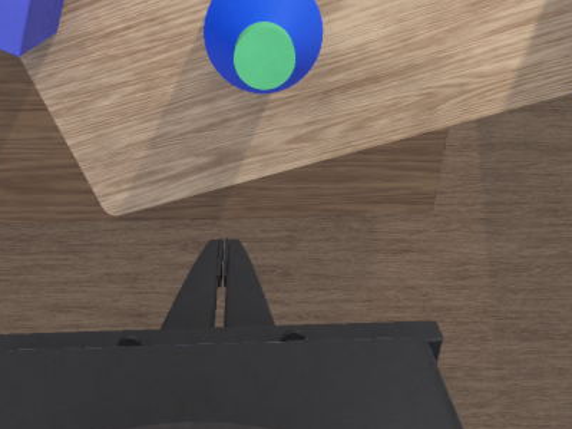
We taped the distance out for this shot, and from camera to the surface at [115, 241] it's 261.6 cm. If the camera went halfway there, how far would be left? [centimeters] That would be 130.8 cm.
